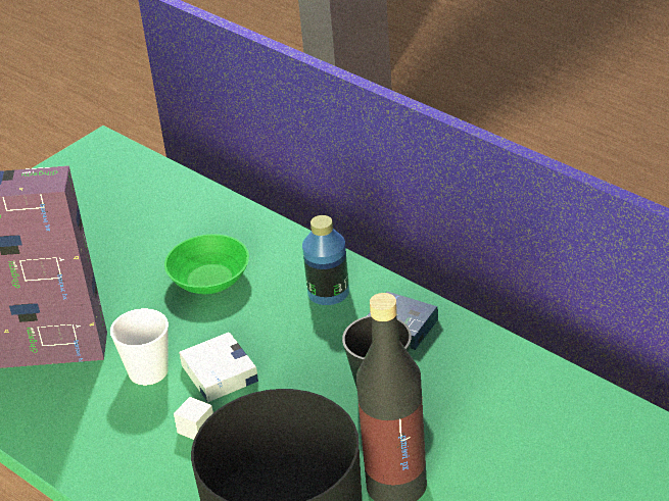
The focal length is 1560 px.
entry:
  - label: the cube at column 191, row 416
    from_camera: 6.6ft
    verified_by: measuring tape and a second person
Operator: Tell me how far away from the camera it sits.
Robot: 6.6ft.
